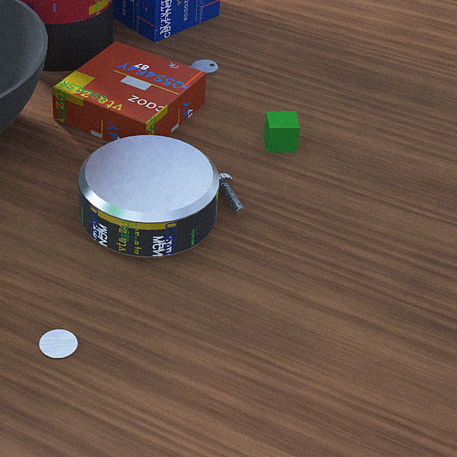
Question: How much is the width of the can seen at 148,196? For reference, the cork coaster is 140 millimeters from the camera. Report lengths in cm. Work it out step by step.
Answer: Depth ≈ 59.1 cm
Opposite edges: (79, 196), (217, 196)
Size in the image = 217 - 79 = 138 px
Focal length ≈ 1000 px
True size = depth × size in the image / focal length = 59.1 × 138 / 1000 = 8.2 cm
